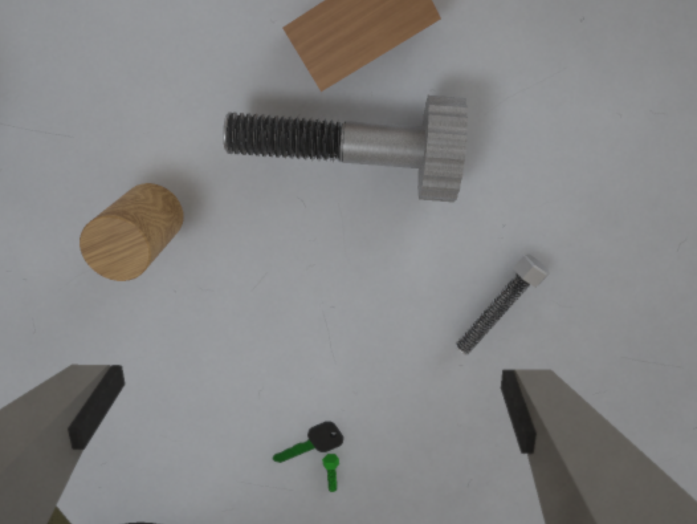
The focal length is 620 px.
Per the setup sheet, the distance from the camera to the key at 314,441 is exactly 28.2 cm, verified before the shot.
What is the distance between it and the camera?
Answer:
28.2 cm
